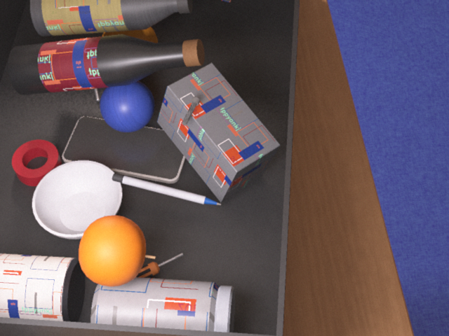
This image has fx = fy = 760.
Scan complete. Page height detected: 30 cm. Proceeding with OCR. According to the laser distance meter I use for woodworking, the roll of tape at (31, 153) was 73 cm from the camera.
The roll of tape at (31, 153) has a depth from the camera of 73 cm.
